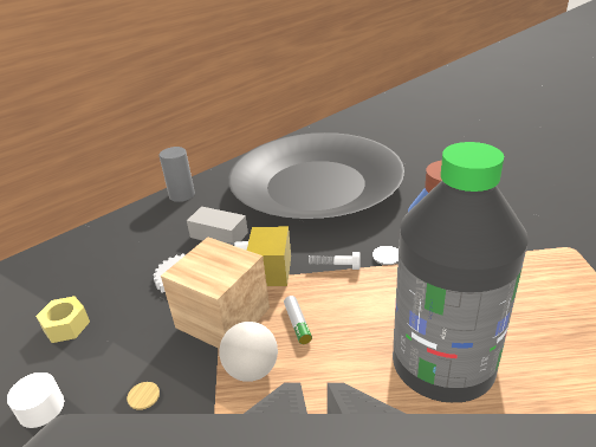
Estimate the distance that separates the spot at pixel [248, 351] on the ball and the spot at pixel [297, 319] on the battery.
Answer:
Straight-line distance, the spot at pixel [248, 351] on the ball to the spot at pixel [297, 319] on the battery: 6.4 centimeters.
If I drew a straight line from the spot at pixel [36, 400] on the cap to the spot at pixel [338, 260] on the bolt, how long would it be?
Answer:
A string stretched from the spot at pixel [36, 400] on the cap to the spot at pixel [338, 260] on the bolt would measure 24.8 centimeters.
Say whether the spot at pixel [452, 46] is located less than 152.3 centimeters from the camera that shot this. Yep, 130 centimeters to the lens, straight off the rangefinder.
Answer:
Yes.
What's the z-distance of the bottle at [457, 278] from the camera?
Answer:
The distance from the camera to the bottle at [457, 278] is 27.6 centimeters.
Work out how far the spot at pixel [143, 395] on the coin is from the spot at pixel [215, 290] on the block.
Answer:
Measured in 3D, the distance from the spot at pixel [143, 395] on the coin to the spot at pixel [215, 290] on the block is 8.9 centimeters.
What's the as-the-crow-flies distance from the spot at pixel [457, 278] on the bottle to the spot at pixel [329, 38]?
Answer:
The distance from the spot at pixel [457, 278] on the bottle to the spot at pixel [329, 38] is 83.2 centimeters.
